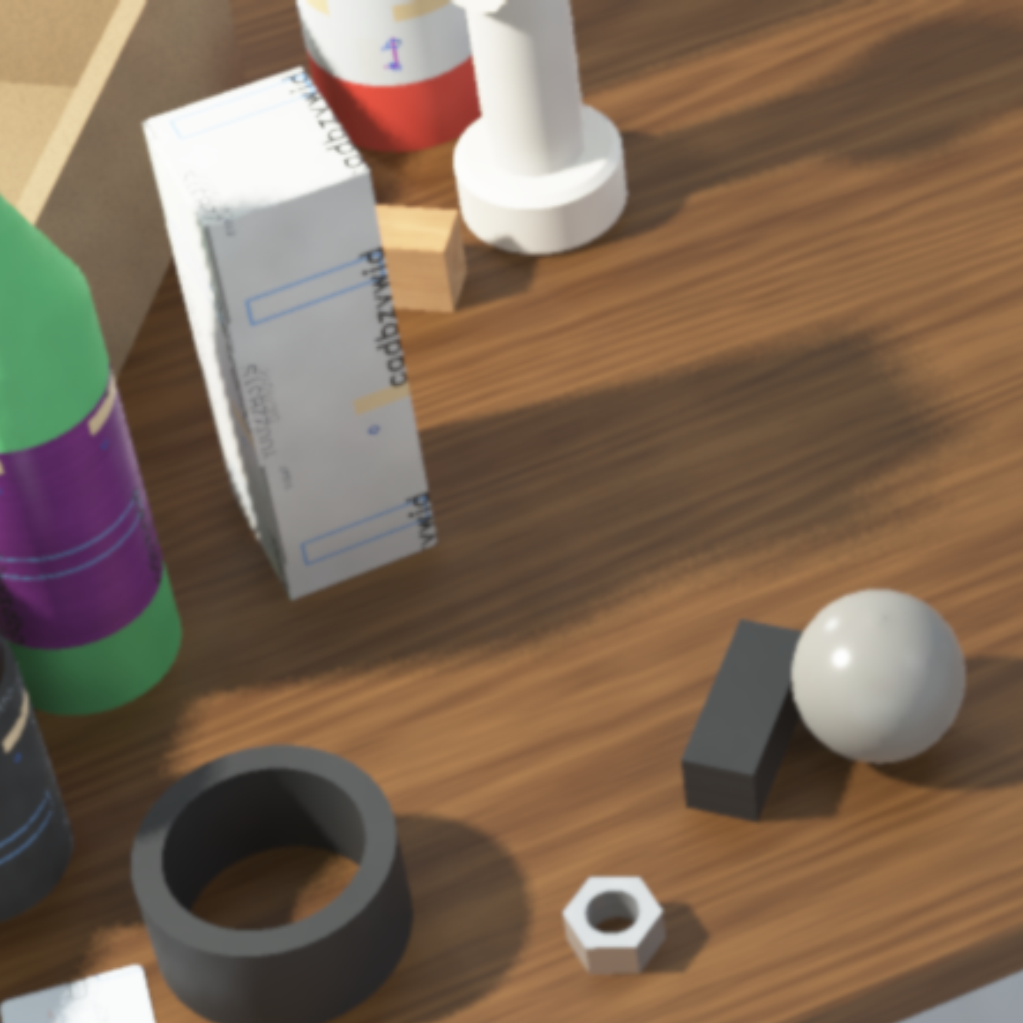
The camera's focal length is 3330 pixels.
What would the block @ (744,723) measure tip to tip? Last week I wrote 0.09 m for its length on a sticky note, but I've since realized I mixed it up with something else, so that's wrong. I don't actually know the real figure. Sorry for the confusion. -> It's about 0.08 m long.
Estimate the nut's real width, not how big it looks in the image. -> Close to 0.04 m.
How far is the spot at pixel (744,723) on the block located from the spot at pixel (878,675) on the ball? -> approx 0.06 m
